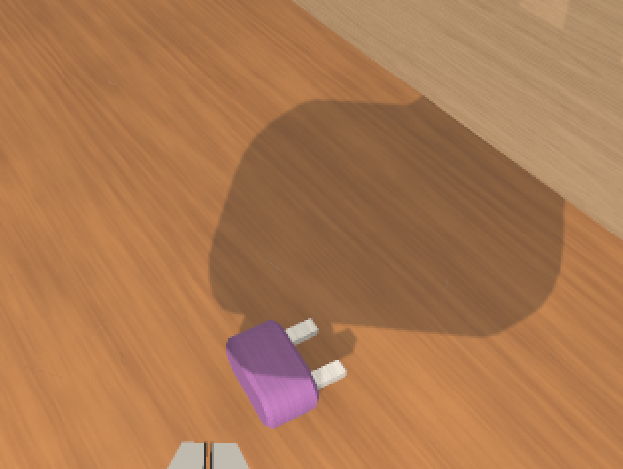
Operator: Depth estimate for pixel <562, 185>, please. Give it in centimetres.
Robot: 170.5 cm
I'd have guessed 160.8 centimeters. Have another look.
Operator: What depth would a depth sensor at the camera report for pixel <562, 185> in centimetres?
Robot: 170.5 cm
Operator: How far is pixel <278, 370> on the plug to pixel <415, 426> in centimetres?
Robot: 6 cm
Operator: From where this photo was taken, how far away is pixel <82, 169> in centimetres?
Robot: 33.5 cm
